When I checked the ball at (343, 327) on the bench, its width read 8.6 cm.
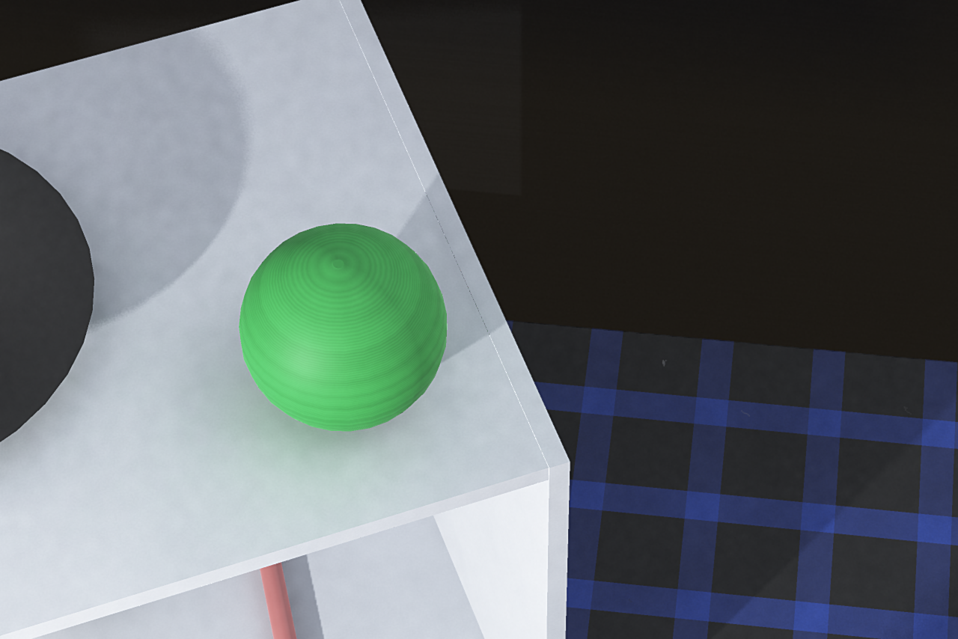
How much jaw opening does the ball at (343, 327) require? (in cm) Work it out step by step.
Actual size ≈ 8.6 cm (from the question)
There's nothing to calculate: the width is 8.6 cm.
